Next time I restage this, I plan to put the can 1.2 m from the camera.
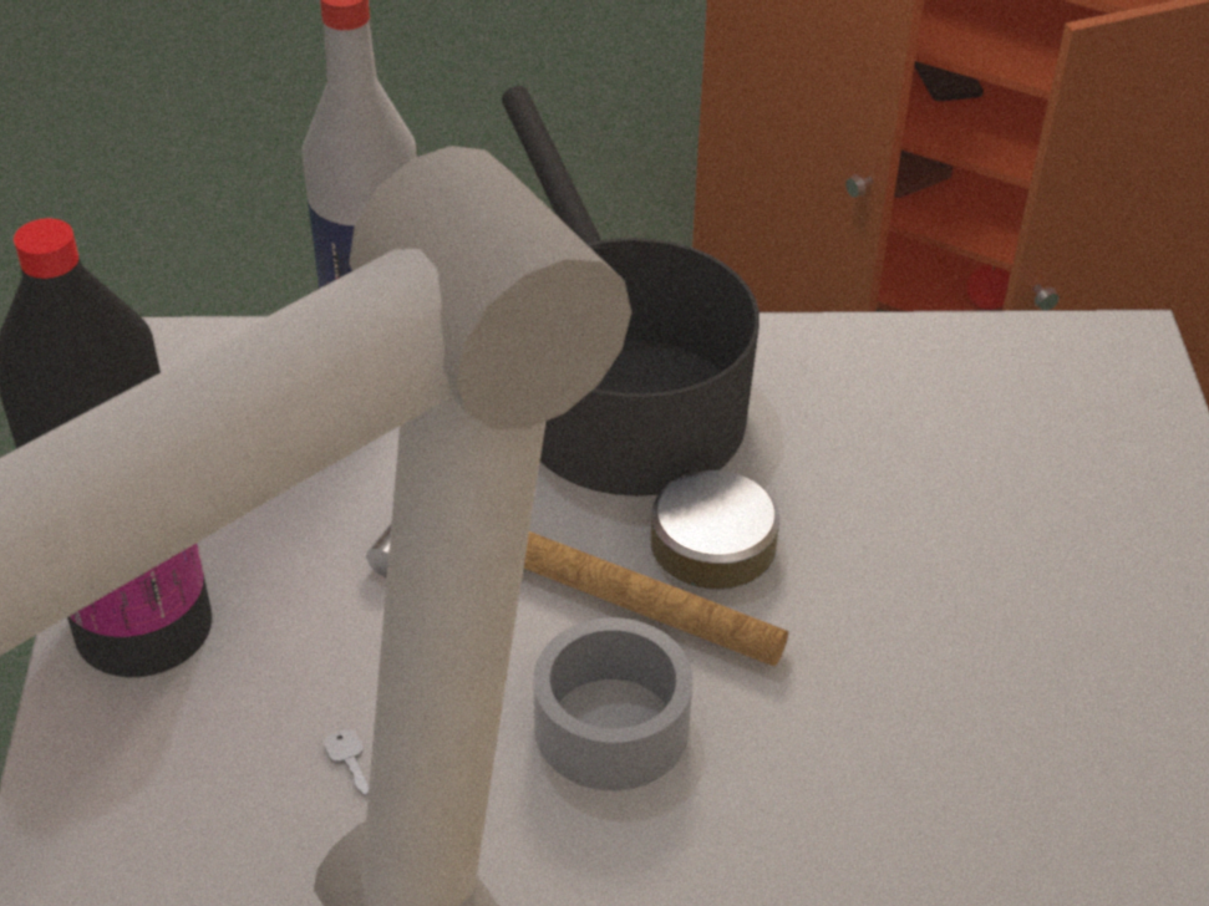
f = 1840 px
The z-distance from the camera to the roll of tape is 1.15 m.
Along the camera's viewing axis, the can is 1.206 m out.
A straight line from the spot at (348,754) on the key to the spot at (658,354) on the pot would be 0.42 m long.
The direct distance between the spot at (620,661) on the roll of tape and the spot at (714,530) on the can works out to 0.117 m.
